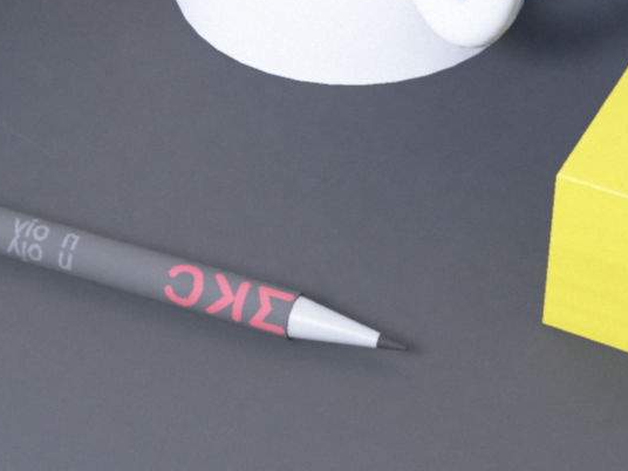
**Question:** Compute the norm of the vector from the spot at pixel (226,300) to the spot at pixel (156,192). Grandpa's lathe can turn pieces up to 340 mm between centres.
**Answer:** 44 mm

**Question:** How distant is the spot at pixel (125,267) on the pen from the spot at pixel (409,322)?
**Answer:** 56 mm

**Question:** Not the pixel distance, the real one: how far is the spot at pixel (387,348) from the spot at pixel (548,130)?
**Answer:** 80 mm

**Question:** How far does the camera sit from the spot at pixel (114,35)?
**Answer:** 503 mm

